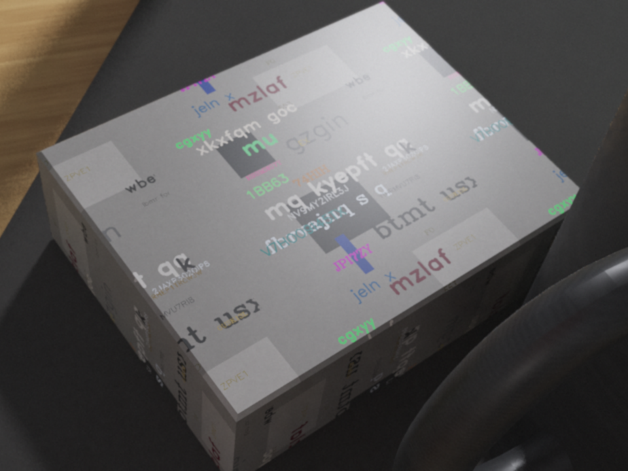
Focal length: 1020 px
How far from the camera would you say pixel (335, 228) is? 0.19 m.
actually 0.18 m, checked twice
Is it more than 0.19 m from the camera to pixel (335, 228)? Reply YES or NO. NO.
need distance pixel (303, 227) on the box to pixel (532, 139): 0.08 m.
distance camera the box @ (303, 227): 0.18 m.
